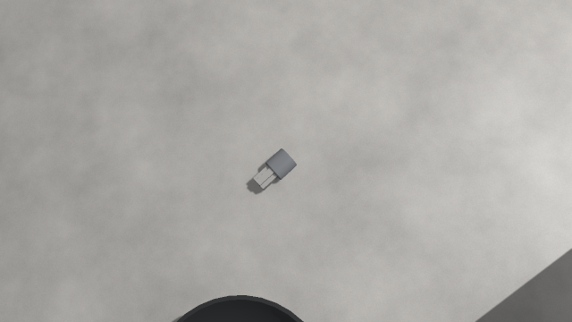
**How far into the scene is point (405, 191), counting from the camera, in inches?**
16.1

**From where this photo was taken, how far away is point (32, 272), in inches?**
16.4

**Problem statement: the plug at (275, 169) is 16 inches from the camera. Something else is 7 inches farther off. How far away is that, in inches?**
23

